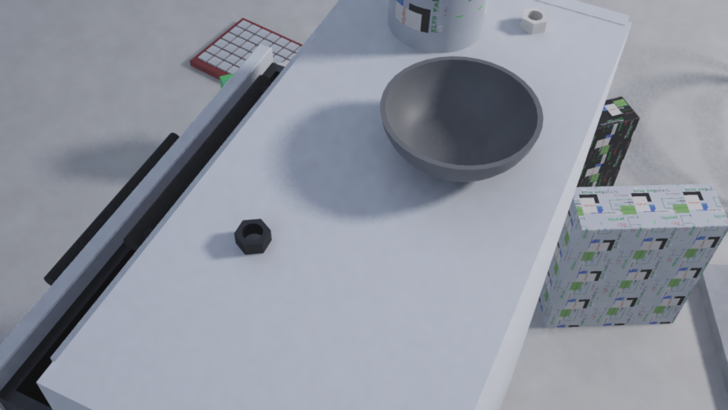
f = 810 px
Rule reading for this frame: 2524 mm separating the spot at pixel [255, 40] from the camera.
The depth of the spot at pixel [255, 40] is 2524 mm.
